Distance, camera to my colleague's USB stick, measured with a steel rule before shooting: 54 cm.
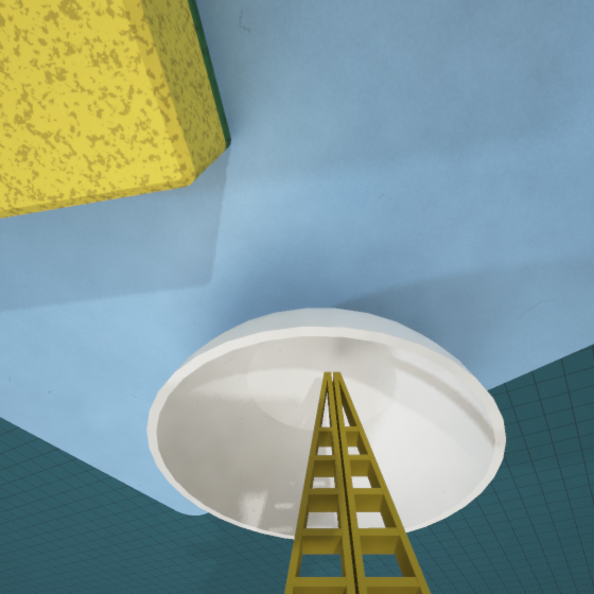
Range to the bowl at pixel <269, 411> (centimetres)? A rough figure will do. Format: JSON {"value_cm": 16}
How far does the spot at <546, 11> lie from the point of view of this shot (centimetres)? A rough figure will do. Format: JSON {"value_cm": 8}
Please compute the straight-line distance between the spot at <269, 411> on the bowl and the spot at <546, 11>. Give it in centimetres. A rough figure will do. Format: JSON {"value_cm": 15}
